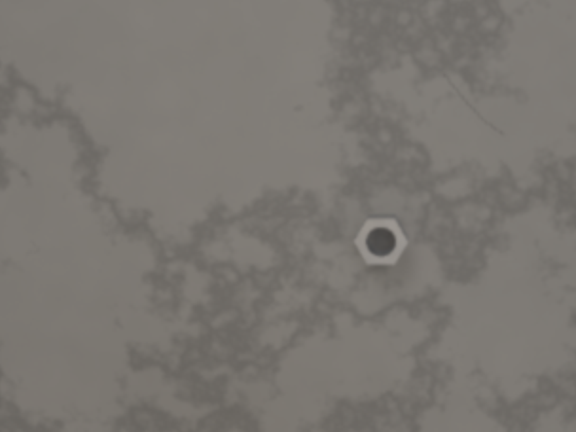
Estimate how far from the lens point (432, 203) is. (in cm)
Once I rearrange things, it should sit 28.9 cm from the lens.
24.2 cm
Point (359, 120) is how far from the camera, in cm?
24 cm
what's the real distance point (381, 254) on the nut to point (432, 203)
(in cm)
2 cm
